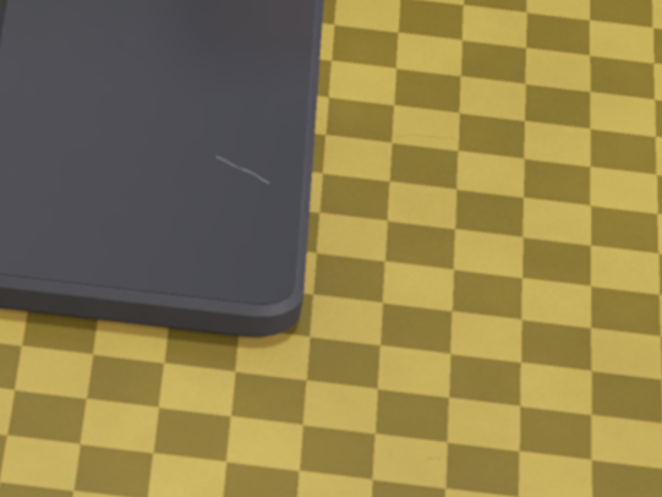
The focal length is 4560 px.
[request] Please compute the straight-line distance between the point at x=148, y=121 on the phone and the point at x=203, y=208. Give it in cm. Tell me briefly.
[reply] Around 3.2 centimetres, point to point.
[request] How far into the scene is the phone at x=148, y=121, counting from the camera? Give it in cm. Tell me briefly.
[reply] Approximately 96.5 centimetres.
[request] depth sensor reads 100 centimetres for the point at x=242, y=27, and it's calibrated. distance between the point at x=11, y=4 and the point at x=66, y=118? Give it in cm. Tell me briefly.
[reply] Straight line: 4.4 centimetres.
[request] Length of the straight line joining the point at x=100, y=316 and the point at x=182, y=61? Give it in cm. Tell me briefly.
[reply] 8.6 centimetres
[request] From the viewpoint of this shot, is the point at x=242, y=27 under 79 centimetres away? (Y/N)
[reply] N
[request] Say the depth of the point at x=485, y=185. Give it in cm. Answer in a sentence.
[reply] The depth is 97.7 centimetres.
